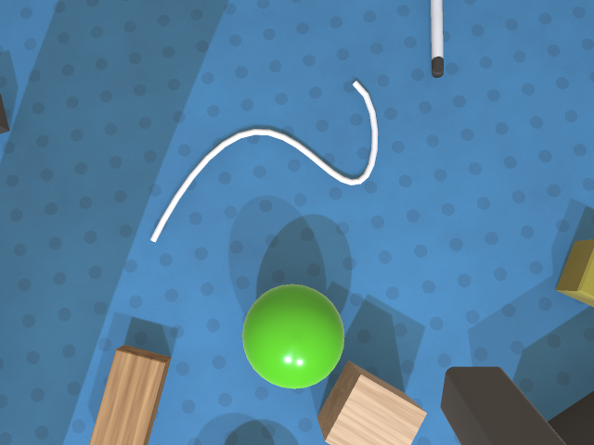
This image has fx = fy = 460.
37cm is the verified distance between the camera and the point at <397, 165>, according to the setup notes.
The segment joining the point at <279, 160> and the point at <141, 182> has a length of 11cm.
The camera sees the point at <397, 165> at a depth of 37cm.
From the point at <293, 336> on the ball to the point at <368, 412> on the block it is 7cm.
